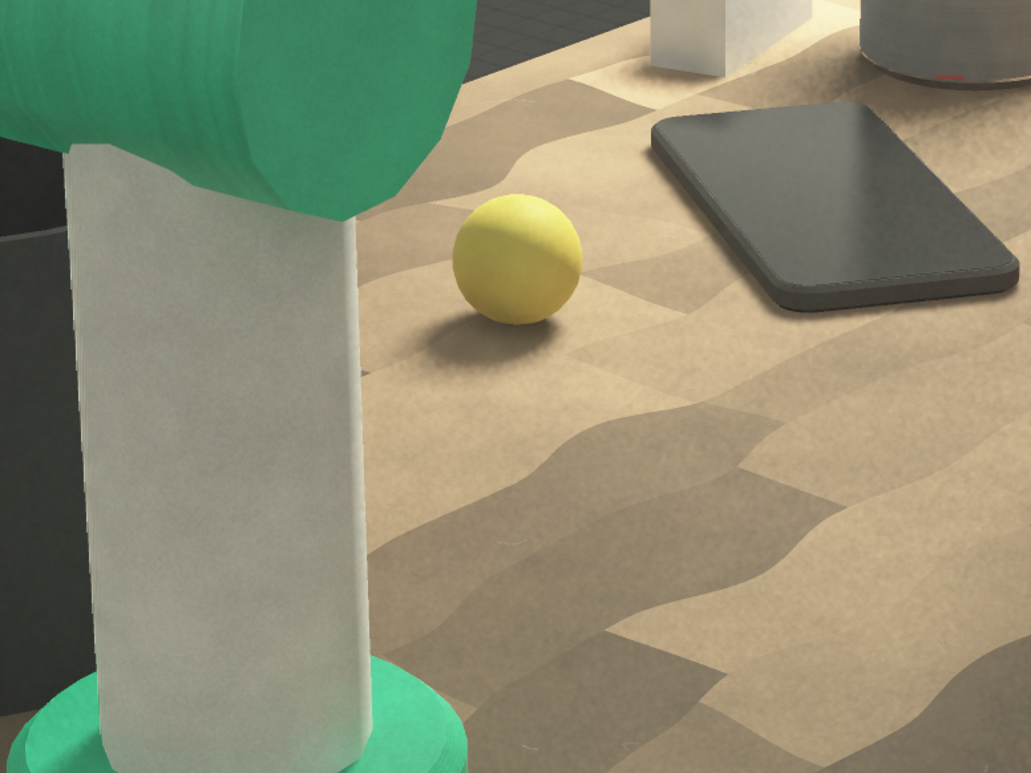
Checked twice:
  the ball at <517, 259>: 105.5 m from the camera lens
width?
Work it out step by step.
105.5 m can't be right, so I'll go by the picture.
Depth ≈ 105.5 cm
Edge pixels: (452, 258), (581, 258)
Size in pixels = 581 - 452 = 129 px
Focal length ≈ 3780 px
Real size = depth * size in pixels / focal length = 105.5 * 129 / 3780 = 3.6 cm
